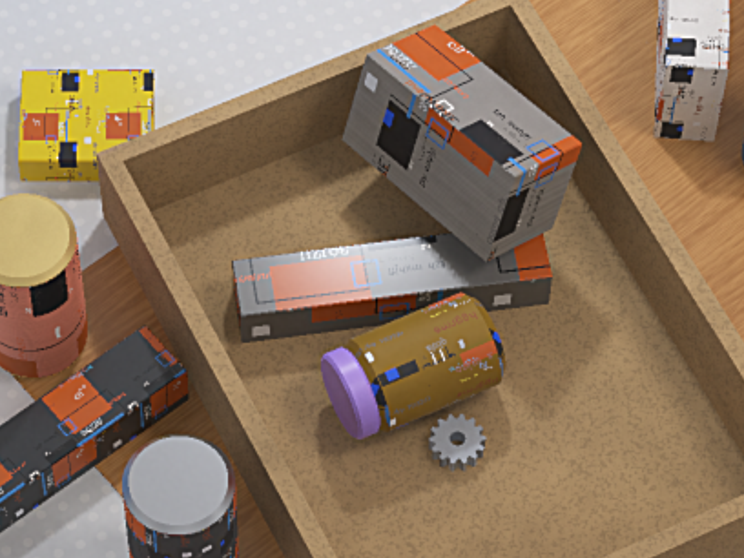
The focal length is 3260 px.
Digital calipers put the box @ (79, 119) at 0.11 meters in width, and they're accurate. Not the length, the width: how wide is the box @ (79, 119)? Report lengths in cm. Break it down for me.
Real size = 11.0 cm (your figure)
There's nothing to calculate: the width is 11.0 cm.
